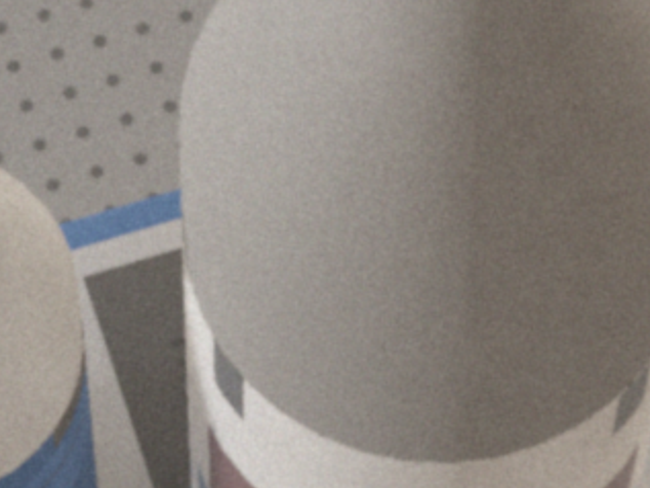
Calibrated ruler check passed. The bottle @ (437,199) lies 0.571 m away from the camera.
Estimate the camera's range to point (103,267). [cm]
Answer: 78.6
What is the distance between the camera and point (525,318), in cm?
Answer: 58.7
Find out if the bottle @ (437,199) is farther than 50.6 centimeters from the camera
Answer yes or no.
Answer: yes
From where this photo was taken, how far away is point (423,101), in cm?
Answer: 56
